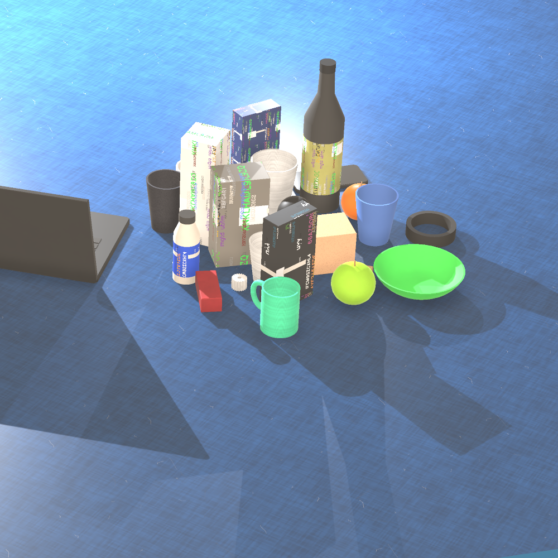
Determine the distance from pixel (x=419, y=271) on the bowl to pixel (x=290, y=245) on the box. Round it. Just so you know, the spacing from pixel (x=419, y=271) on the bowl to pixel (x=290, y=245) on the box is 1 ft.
1 ft

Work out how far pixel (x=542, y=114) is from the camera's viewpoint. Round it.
~15 ft

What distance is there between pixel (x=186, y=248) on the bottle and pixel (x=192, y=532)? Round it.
~2 ft

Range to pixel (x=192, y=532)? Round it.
~11 ft

